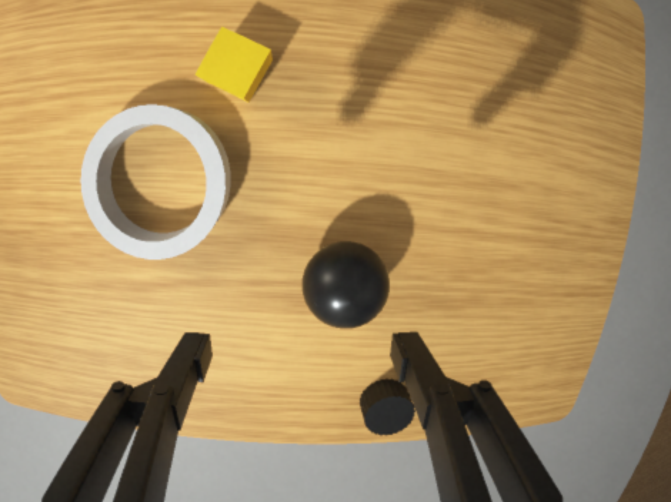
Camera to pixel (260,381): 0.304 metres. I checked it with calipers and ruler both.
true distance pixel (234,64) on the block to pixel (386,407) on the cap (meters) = 0.263
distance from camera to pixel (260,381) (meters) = 0.304
